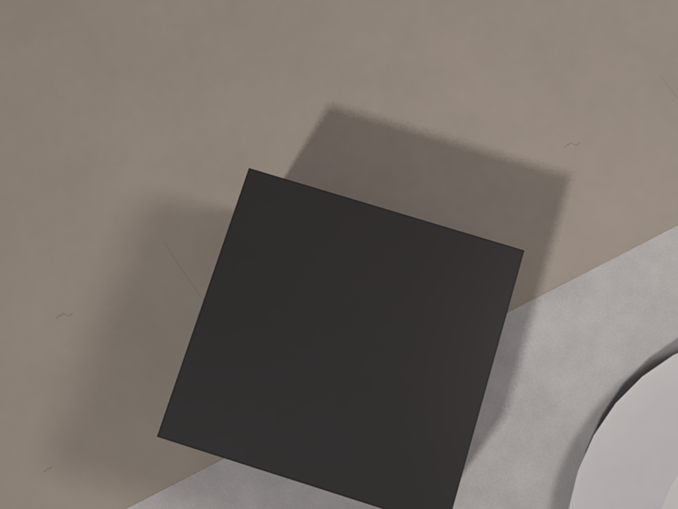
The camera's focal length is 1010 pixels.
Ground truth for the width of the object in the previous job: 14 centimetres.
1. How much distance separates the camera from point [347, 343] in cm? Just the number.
46.6
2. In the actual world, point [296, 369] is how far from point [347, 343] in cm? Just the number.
2.6
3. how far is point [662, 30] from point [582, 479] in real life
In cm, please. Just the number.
26.5
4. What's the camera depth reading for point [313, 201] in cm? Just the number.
48
